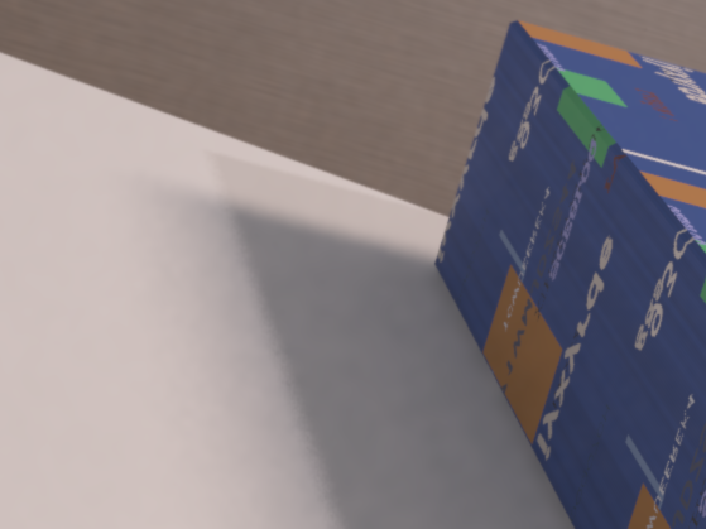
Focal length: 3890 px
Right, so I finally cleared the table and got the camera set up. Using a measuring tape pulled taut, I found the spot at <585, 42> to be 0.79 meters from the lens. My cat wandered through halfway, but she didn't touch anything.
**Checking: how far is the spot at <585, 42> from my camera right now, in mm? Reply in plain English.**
790 millimeters from the camera.

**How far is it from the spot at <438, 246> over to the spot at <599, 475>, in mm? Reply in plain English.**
I get 203 millimeters.

